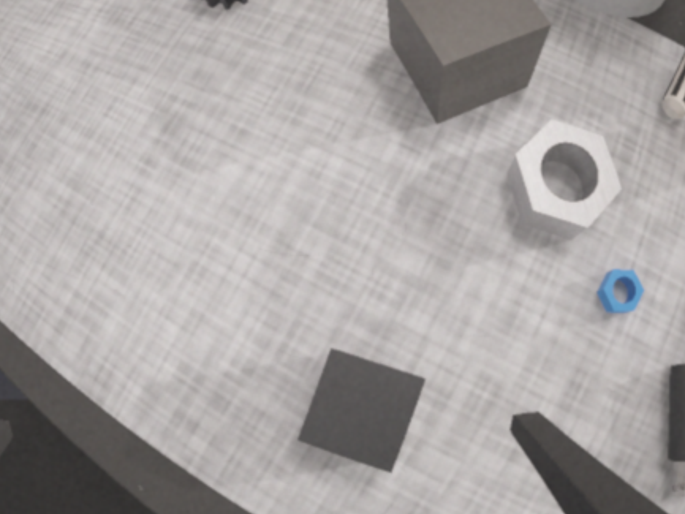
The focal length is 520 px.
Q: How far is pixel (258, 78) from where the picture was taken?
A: The range from the camera to pixel (258, 78) is 22.8 cm.
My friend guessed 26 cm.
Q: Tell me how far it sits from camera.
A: The z-distance from the camera to pixel (258, 78) is 22.8 cm.
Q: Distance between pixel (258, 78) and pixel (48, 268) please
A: Taking depth into account, pixel (258, 78) and pixel (48, 268) are 13.6 cm apart.
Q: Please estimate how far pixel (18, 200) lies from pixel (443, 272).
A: The 3D distance between pixel (18, 200) and pixel (443, 272) comes to 21.2 cm.
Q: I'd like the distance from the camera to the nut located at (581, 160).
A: The distance between the lens and the nut located at (581, 160) is 19.3 cm.
